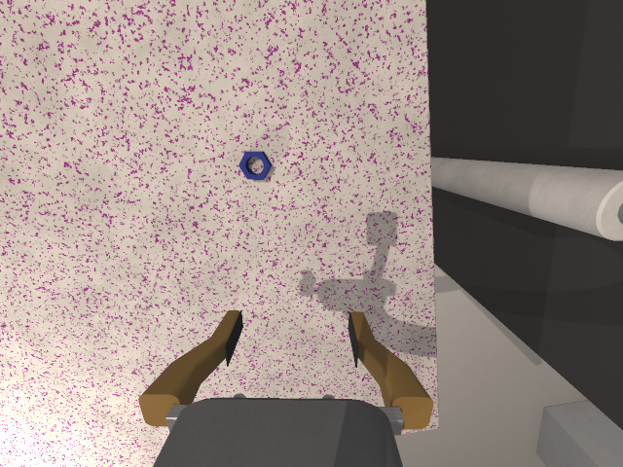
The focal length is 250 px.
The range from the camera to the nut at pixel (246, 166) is 29.6 centimetres.
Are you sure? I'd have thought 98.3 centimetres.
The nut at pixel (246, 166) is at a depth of 29.6 centimetres.
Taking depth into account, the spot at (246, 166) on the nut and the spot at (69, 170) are 21.9 centimetres apart.
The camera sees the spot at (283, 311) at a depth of 37.7 centimetres.
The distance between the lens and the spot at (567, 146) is 43.1 centimetres.
